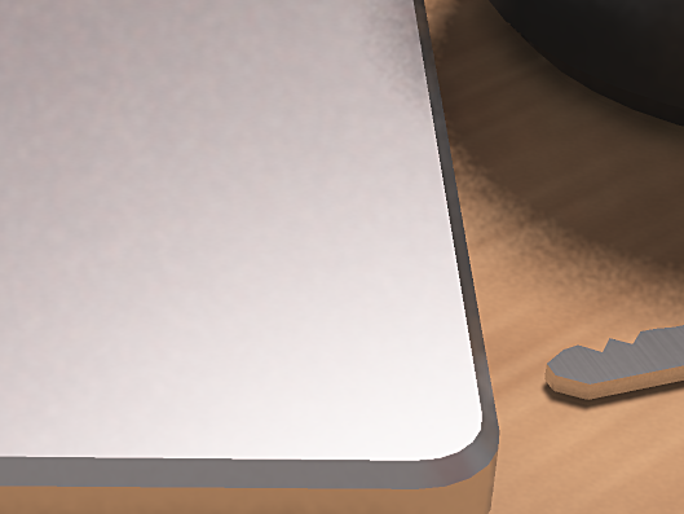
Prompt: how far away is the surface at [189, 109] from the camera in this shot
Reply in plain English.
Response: The camera depth at the surface at [189, 109] is 25.8 centimeters.

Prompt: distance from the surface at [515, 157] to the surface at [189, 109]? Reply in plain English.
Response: The straight-line distance between the surface at [515, 157] and the surface at [189, 109] is 4.6 centimeters.

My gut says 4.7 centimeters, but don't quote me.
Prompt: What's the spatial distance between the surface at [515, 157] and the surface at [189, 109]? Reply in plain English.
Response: As the crow flies, the surface at [515, 157] to the surface at [189, 109] is 4.6 centimeters.

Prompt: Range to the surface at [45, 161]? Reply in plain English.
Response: Measured from the camera, the surface at [45, 161] is 24.6 centimeters away.

